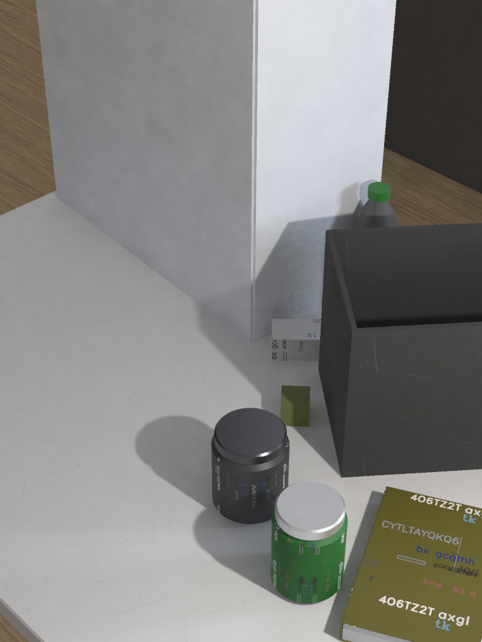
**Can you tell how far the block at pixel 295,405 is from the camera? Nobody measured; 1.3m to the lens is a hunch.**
Approximately 1.48m.

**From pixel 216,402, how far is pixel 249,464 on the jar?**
Approximately 0.23m.

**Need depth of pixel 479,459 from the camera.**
Approximately 1.43m.

